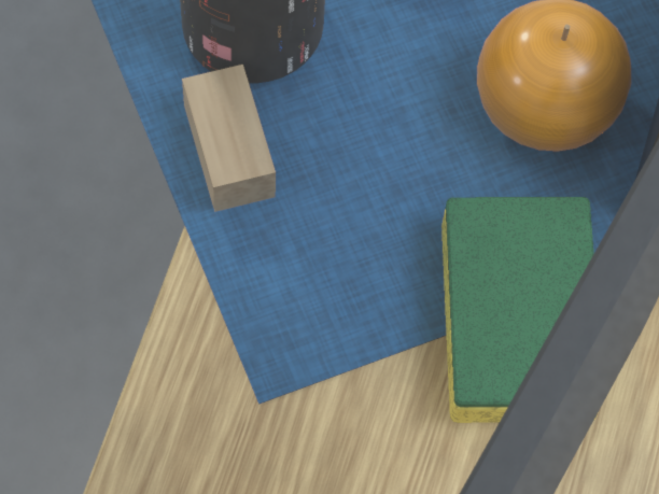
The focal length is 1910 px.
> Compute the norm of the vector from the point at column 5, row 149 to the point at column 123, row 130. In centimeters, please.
11.6 cm
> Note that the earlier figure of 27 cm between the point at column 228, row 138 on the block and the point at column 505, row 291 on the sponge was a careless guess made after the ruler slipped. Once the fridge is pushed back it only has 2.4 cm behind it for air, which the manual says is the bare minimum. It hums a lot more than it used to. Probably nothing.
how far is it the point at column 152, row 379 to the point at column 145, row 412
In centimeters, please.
1.6 cm
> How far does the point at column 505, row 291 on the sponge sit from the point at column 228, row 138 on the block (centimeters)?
14.7 cm
